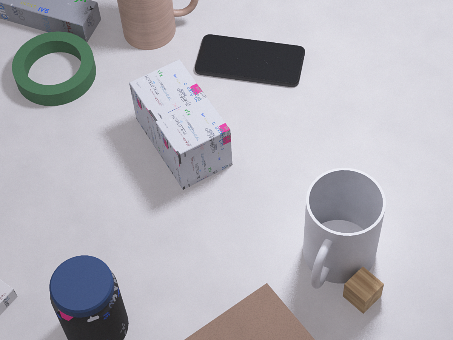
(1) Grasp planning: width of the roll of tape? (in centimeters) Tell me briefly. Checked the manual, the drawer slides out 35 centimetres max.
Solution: Measured across, the roll of tape comes to 10.7 centimetres.
